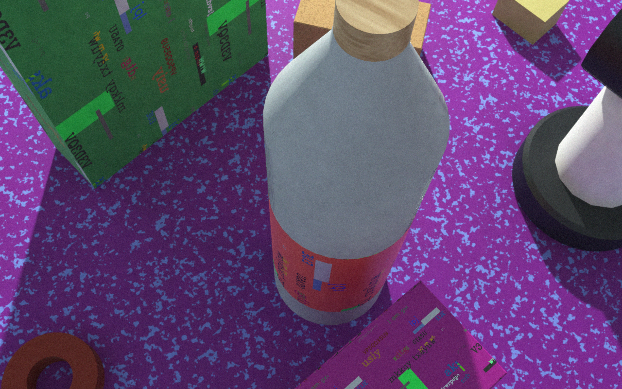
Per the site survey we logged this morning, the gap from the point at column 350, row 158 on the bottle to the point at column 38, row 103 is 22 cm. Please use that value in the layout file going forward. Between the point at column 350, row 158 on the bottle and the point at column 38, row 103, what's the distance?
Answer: 22 cm.
